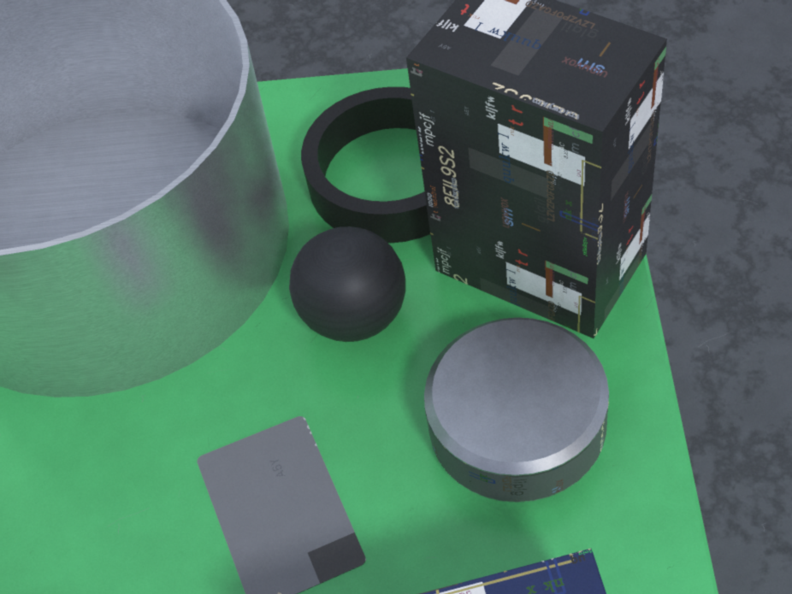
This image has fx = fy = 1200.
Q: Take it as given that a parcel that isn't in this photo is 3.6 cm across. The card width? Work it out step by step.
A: Distance ≈ 55.2 cm
Edges: (224, 535), (334, 487)
Size in pixels = √((334 − 224)² + (535 − 487)²) = 120 px
Physical size = distance × size in pixels / focal length = 55.2 × 120 / 1200 = 5.5 cm
